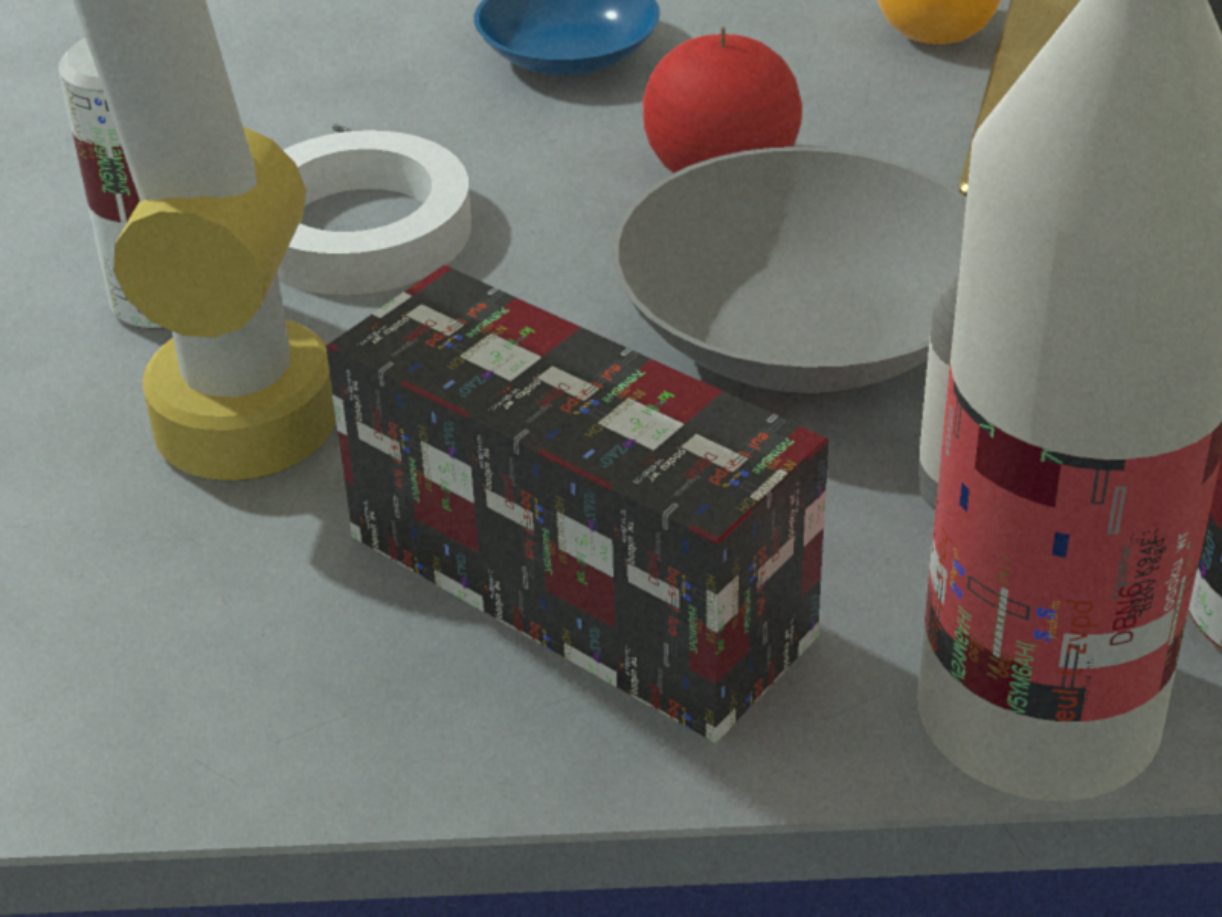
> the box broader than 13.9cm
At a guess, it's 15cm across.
no
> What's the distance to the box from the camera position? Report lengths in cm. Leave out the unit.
68.1
